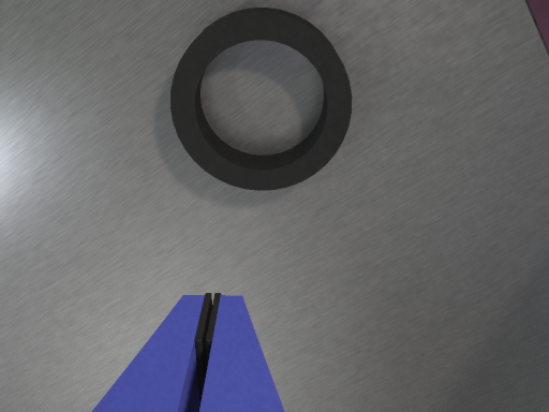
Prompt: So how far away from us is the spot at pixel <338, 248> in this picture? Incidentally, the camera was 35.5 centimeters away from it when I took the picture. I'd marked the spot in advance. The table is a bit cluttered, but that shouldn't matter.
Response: 35.5 centimeters.

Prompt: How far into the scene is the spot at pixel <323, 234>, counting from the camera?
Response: 35 centimeters.

